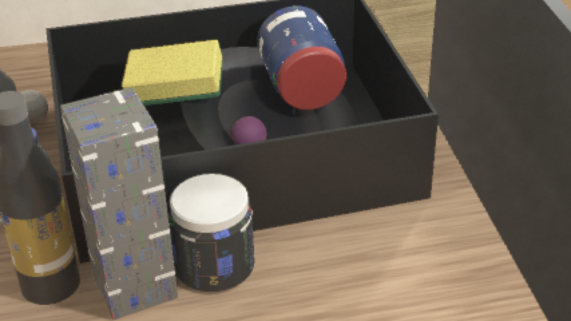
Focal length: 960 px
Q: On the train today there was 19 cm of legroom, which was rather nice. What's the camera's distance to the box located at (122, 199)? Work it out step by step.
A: Actual span ≈ 7.8 cm
Edges: (82, 211), (164, 195)
Apparent span = √((164 − 82)² + (211 − 195)²) = 84 px
Depth = focal length × actual span ÷ apparent span = 960 × 7.8 ÷ 84 = 89.1 cm
